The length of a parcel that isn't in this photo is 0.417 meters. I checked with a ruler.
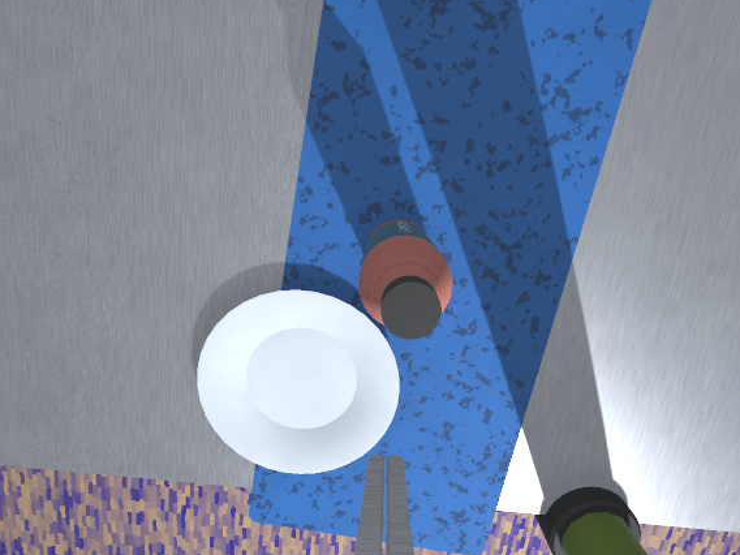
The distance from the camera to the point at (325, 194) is 0.338 meters.
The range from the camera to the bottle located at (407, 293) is 0.196 meters.
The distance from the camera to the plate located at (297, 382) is 0.378 meters.
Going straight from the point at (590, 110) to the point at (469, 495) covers 0.376 meters.
